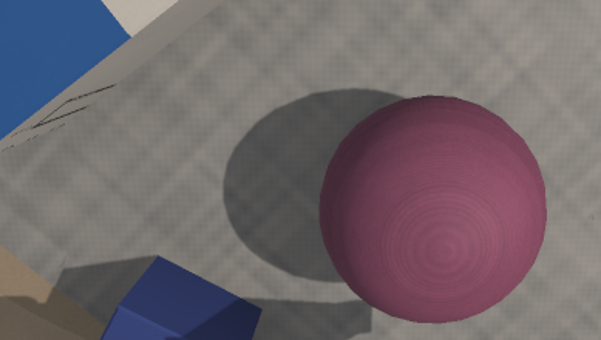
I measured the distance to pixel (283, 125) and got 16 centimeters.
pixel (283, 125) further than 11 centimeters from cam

Yes.

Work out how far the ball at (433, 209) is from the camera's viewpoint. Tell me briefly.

11.3 centimeters.

